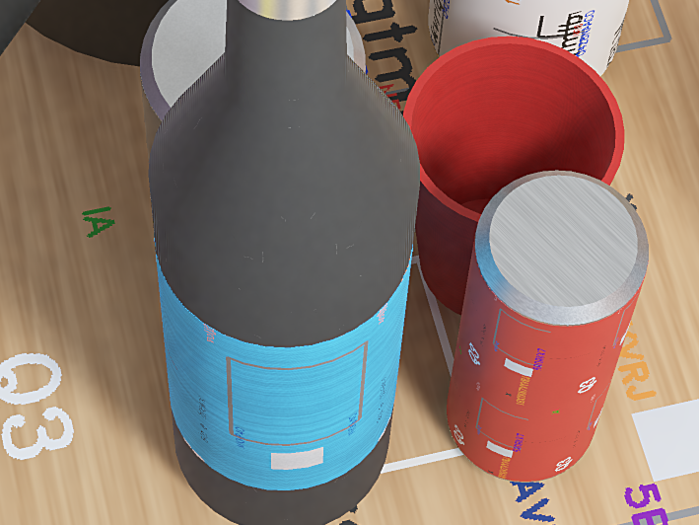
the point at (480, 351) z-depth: 72 cm
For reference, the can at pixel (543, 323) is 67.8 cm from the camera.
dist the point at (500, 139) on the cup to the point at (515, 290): 14.3 cm
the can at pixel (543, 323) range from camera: 67.8 cm
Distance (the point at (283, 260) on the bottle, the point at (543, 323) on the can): 10.4 cm
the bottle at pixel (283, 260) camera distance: 61 cm
